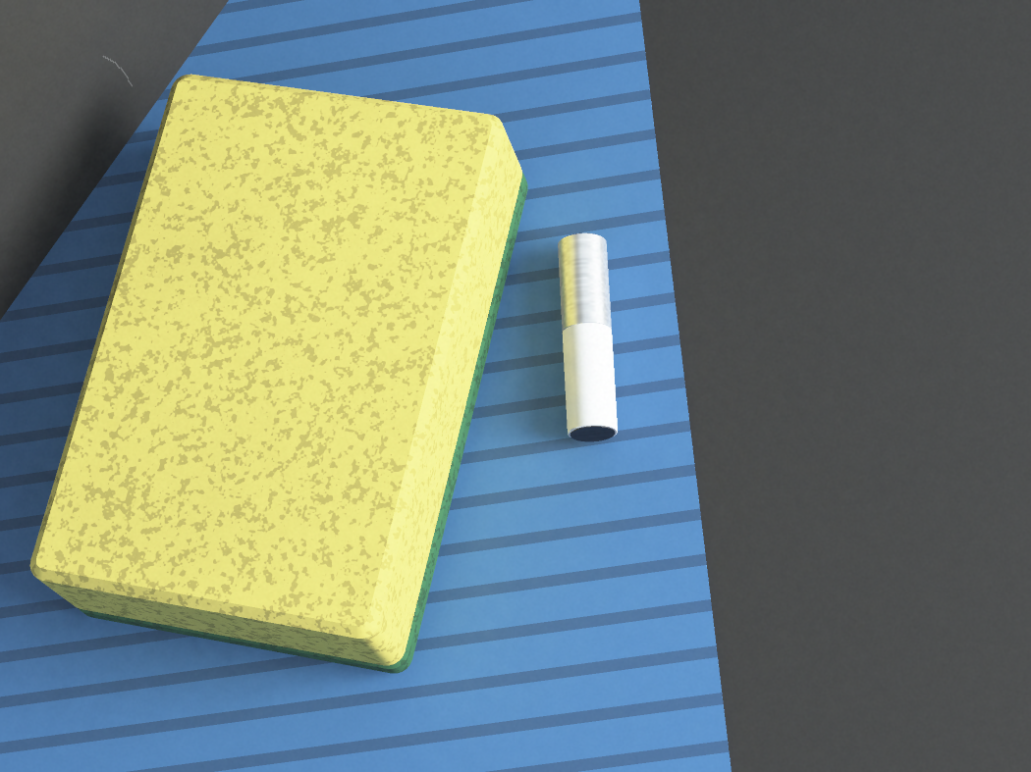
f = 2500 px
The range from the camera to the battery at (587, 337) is 526 mm.
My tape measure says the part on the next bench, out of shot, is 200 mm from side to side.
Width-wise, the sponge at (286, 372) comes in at 79 mm.
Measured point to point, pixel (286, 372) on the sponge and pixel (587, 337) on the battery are 64 mm apart.
